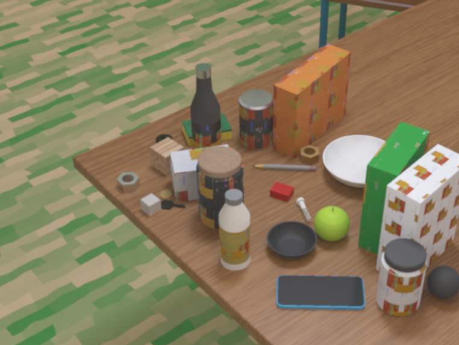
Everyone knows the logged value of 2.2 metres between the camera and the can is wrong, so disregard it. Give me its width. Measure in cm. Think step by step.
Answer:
Distance from the camera: about 171.0 cm
Edge pixels: (239, 119), (272, 119)
Apparent size = 272 - 239 = 33 px
Focal length: about 820 px
Actual size = distance from the camera * apparent size / focal length = 171.0 * 33 / 820 = 6.9 cm
